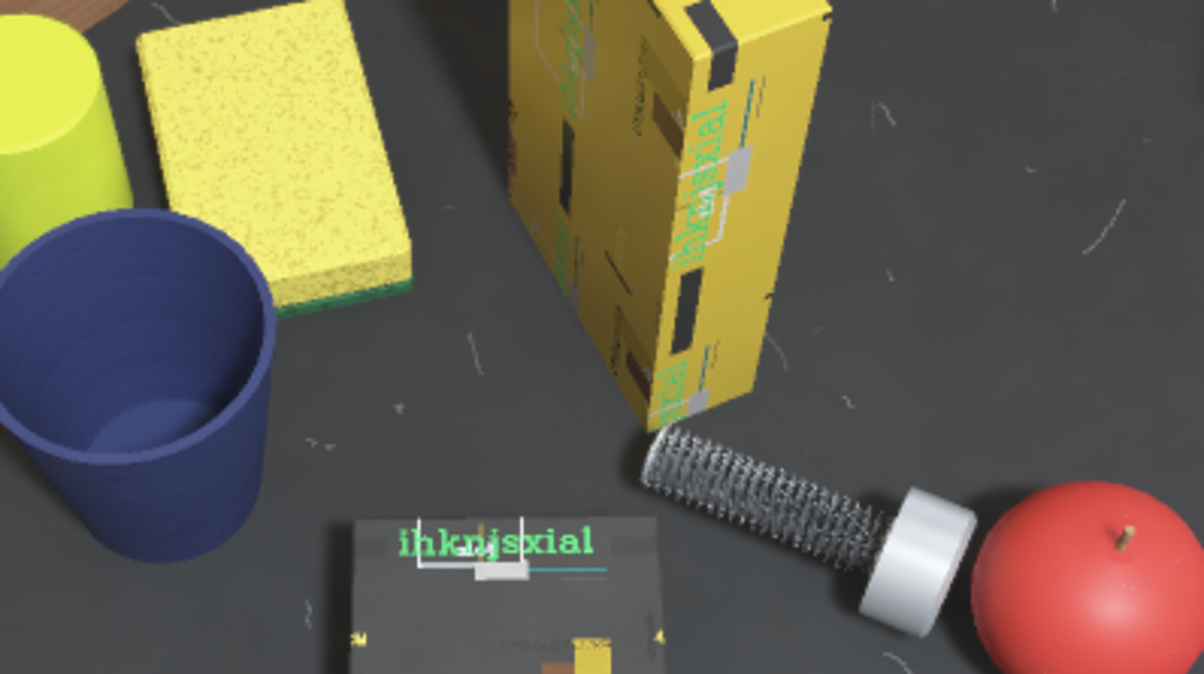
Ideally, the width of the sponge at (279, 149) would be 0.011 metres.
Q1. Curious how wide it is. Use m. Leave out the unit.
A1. 0.066

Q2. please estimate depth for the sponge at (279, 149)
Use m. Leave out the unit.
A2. 0.628

